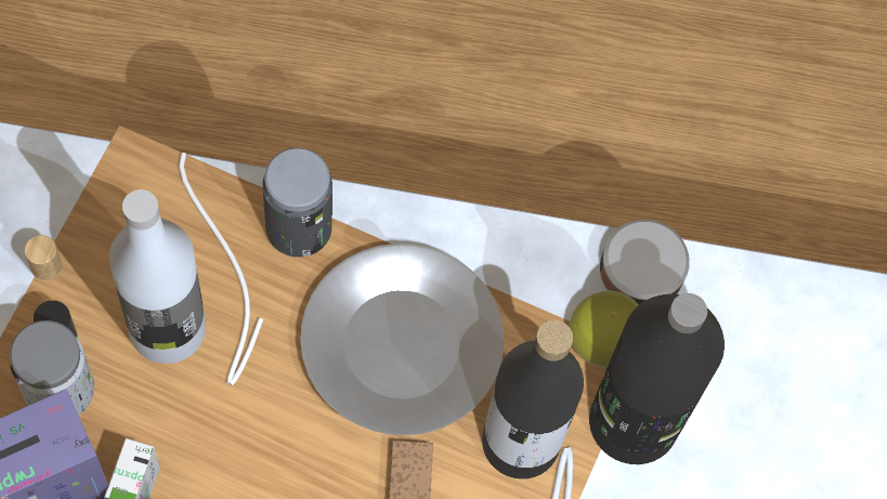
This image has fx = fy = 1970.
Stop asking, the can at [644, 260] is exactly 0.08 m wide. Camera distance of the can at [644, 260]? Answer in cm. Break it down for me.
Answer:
Real size = 8.0 cm (as stated)
Edge pixels: (606, 243), (683, 279)
Size in the image = √((683 − 606)² + (279 − 243)²) = 85 px
Distance = focal length × real size ÷ size in the image = 1970 × 8.0 ÷ 85 = 185.4 cm
